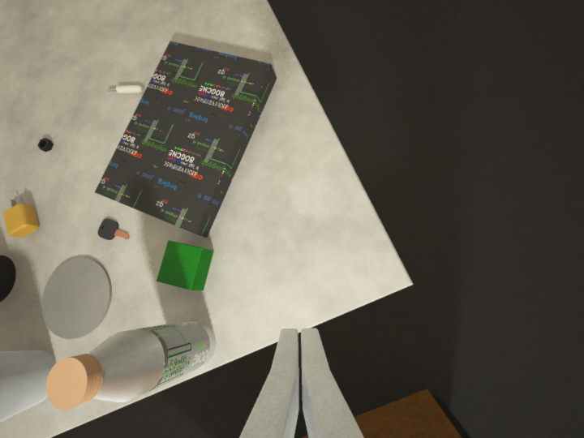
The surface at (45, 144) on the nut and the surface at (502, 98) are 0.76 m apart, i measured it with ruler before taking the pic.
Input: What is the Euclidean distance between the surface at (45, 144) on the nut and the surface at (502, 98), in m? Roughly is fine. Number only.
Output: 0.76
